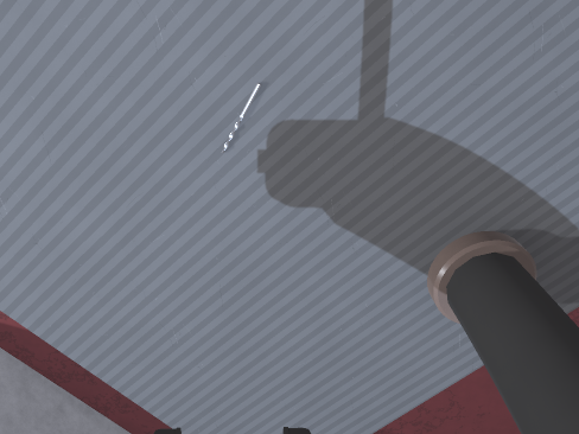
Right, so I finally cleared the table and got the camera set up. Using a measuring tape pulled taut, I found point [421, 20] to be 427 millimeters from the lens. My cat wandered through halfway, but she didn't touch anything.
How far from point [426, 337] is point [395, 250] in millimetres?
120 millimeters
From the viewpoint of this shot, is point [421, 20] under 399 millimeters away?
no
